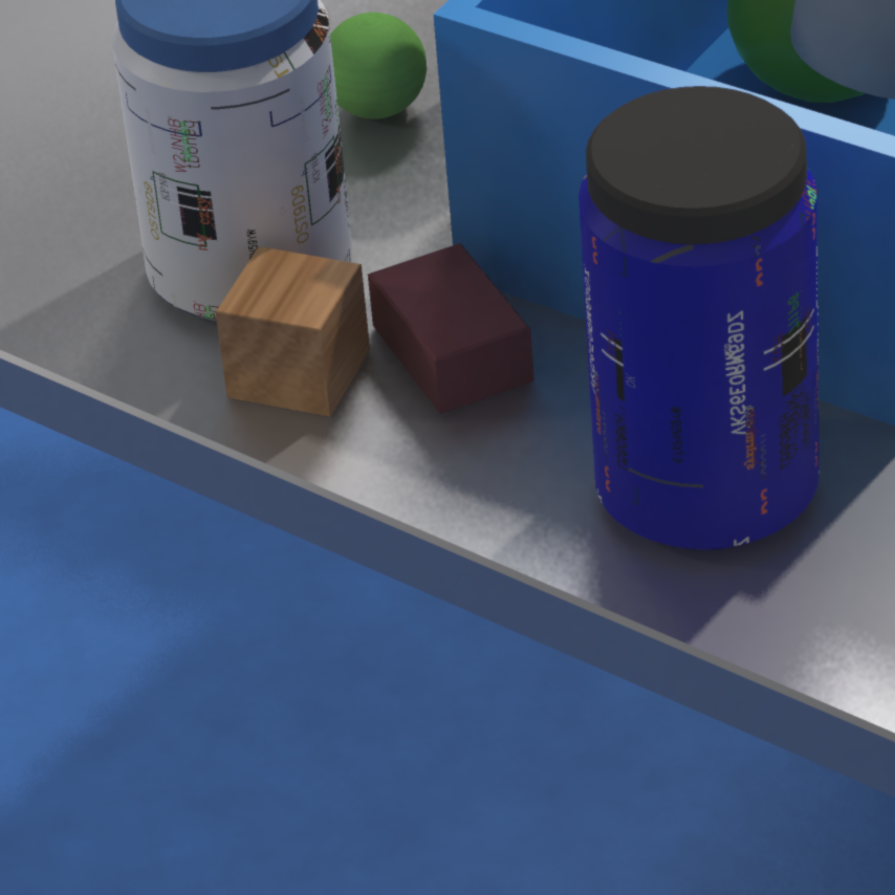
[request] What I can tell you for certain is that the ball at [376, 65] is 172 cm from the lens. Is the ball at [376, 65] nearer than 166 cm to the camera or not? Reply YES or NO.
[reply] NO.
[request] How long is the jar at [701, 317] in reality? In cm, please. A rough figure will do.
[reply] 18 cm.
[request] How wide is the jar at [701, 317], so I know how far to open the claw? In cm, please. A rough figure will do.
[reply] 9 cm.
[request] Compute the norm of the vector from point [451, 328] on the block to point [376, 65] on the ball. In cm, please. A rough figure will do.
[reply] 18 cm.
